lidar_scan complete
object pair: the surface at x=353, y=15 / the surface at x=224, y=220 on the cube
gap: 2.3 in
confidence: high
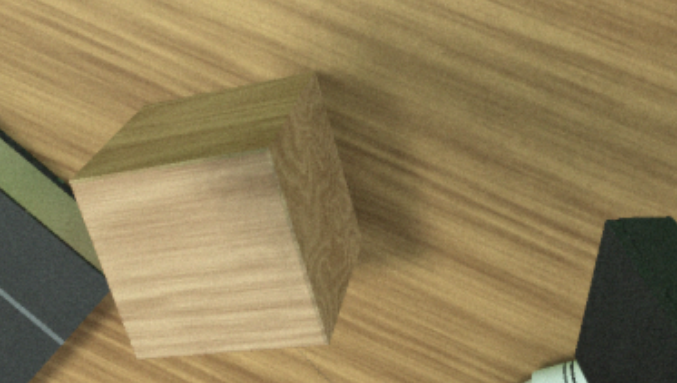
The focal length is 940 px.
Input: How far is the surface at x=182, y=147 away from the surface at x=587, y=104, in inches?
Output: Straight line: 3.5 in.
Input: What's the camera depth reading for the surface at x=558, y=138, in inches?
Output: The camera is 8.7 in from the surface at x=558, y=138.
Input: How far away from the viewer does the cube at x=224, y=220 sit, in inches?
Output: It's 7.6 in away.
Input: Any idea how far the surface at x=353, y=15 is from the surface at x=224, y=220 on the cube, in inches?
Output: It comes to 2.3 in.
